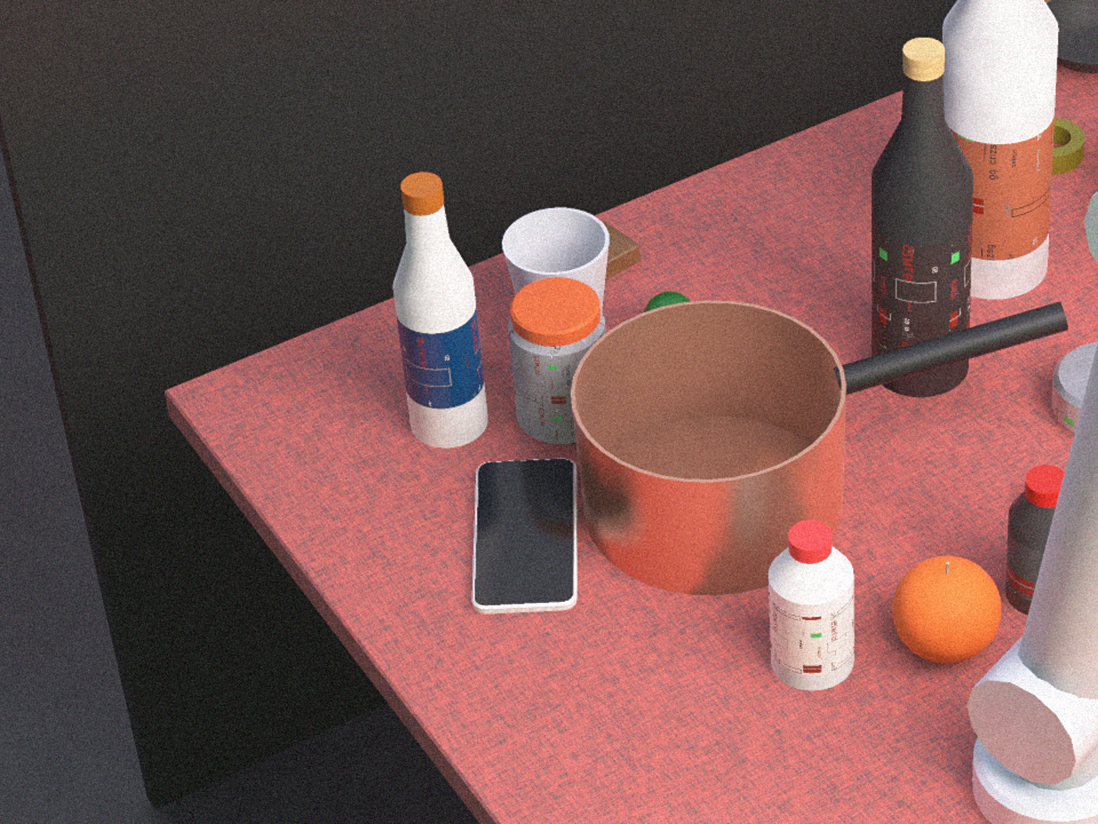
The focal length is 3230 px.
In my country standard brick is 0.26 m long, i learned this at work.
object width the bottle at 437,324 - 0.06 m
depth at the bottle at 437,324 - 2.39 m
